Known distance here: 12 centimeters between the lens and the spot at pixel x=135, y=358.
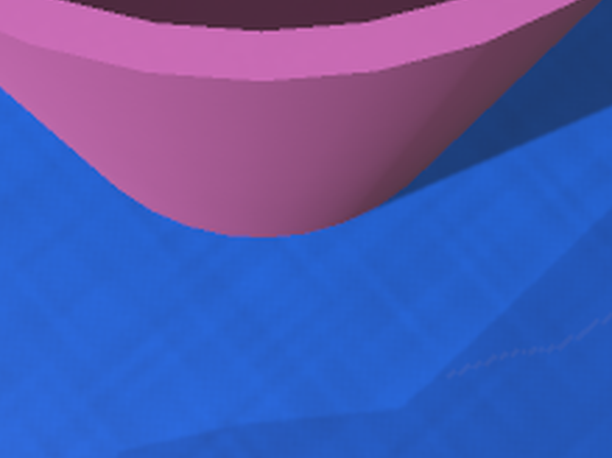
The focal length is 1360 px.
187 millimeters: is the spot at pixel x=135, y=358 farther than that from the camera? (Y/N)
N.

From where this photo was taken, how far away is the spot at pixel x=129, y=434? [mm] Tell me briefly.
In camera coordinates, the spot at pixel x=129, y=434 has a depth of 118 millimeters.

